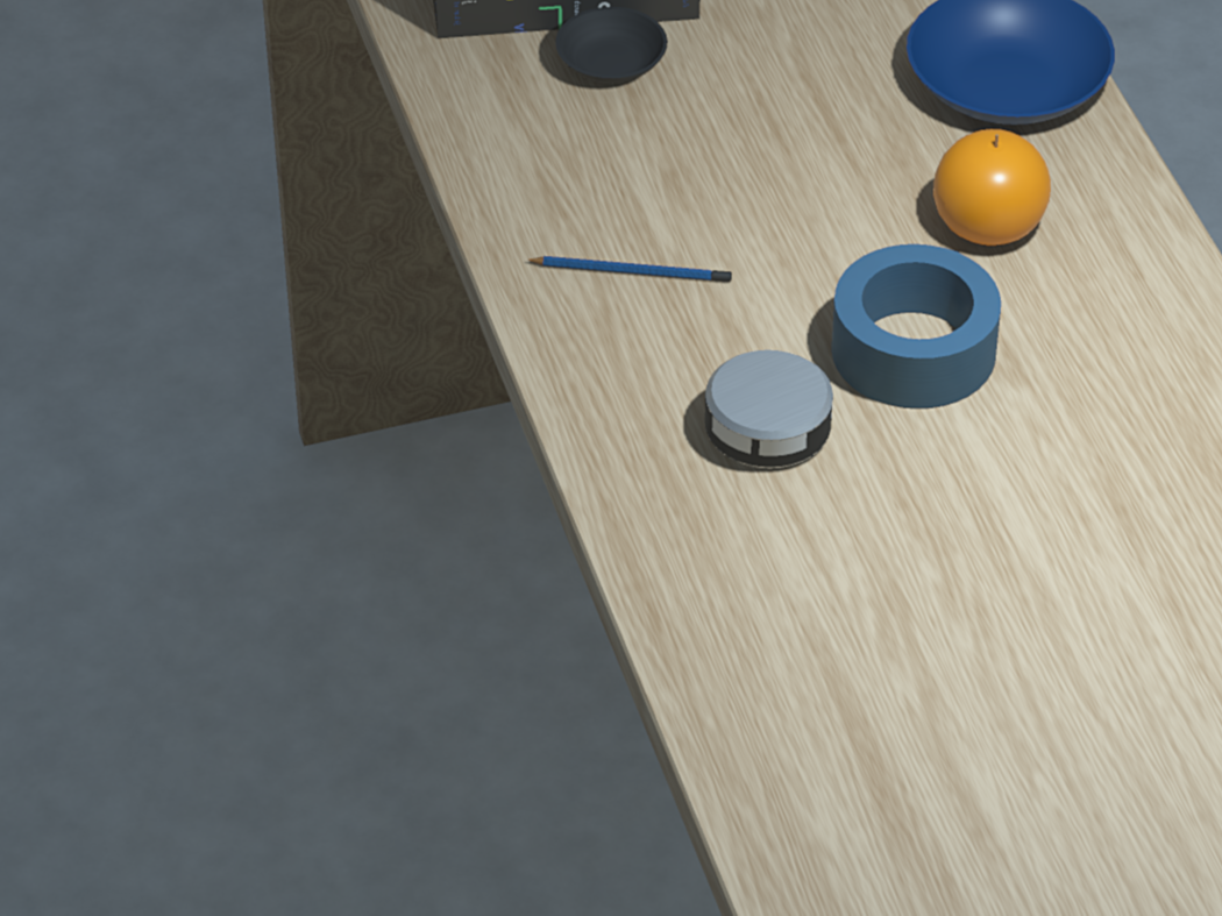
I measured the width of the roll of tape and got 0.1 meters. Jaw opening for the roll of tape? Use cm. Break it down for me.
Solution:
Real span: about 10.0 cm, as given
So the width is 10.0 cm.
